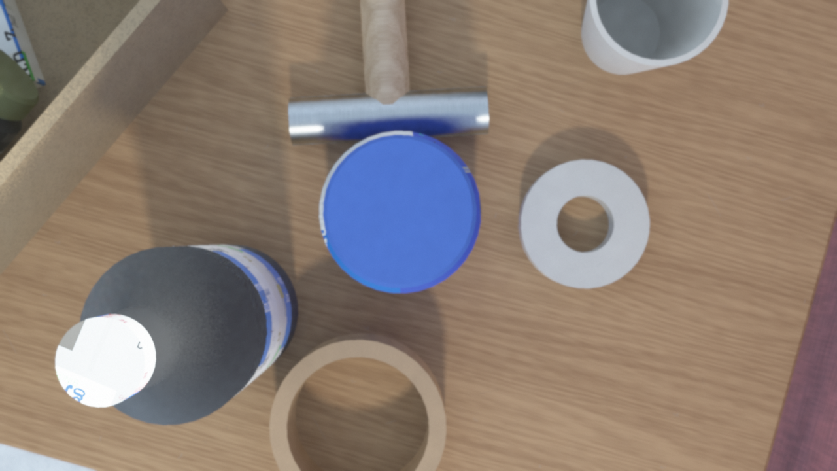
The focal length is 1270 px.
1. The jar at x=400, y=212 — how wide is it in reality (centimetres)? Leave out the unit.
8
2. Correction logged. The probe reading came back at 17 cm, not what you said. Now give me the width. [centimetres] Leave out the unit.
17
